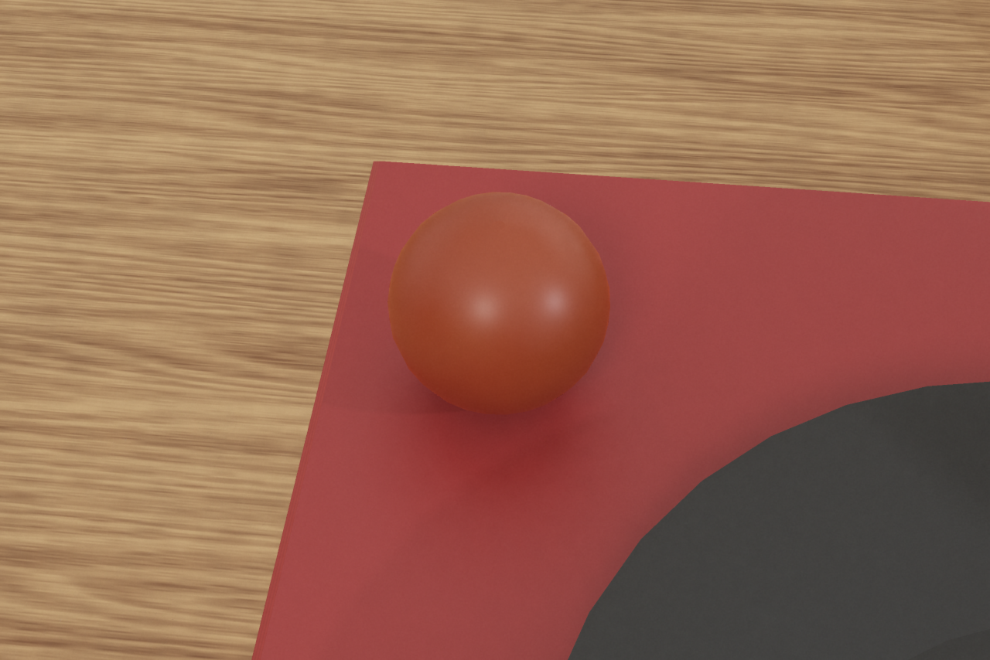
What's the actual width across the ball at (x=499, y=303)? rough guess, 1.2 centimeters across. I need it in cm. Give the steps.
Distance from the camera ≈ 21.0 cm
Edges: (401, 355), (597, 251)
Apparent span = √((597 − 401)² + (355 − 251)²) = 222 px
Focal length ≈ 1210 px
Real span = distance from the camera × apparent span ÷ focal length = 21.0 × 222 ÷ 1210 = 3.9 cm
